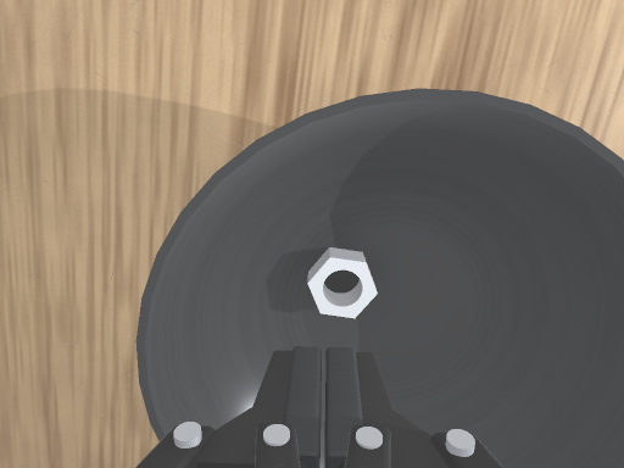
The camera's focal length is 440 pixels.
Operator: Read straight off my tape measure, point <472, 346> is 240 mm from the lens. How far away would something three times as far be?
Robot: 720 mm.
